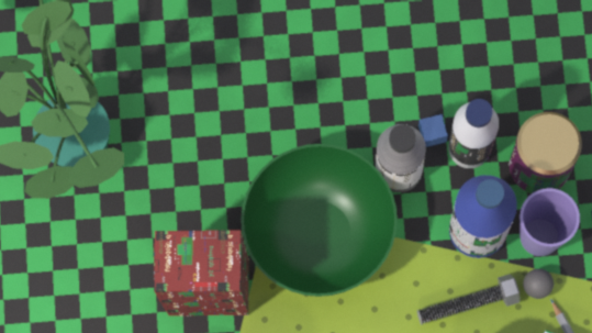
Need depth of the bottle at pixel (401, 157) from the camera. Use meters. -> The depth at the bottle at pixel (401, 157) is 2.03 m.
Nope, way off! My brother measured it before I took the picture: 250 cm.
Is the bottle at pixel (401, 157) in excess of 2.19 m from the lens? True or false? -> True.
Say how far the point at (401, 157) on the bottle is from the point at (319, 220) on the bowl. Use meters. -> Taking depth into account, the point at (401, 157) on the bottle and the point at (319, 220) on the bowl are 0.2 m apart.
